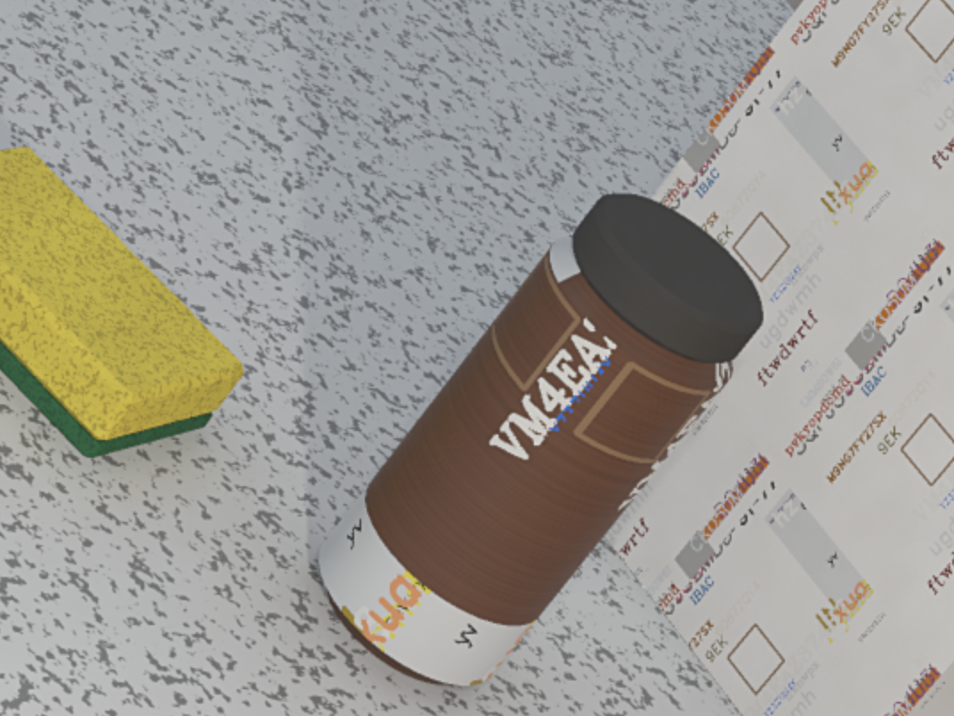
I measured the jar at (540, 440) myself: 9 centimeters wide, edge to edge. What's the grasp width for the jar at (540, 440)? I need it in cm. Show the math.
Actual size ≈ 9.0 cm (your figure)
There's nothing to calculate: the width is 9.0 cm.
